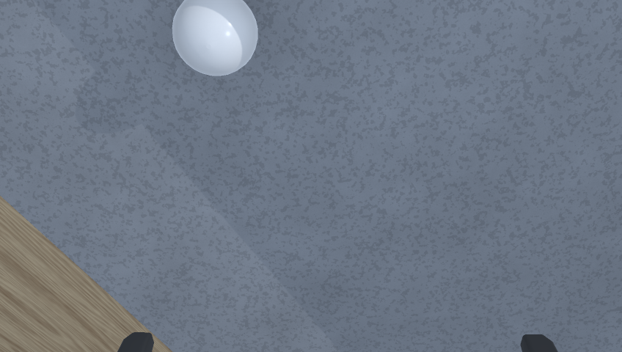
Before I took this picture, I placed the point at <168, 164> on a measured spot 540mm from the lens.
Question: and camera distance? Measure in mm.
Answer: 540mm

